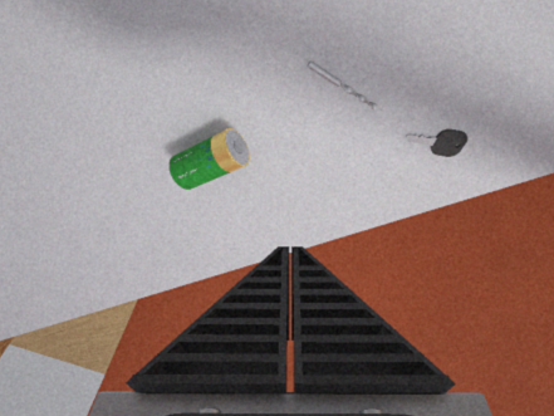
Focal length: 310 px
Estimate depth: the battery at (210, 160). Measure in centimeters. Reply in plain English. Close to 24.2 centimeters.
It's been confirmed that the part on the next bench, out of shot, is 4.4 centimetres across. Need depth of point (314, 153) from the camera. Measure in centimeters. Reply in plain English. Depth: 26.5 centimeters.
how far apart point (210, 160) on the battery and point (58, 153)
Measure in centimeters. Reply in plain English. I get 16.5 centimeters.
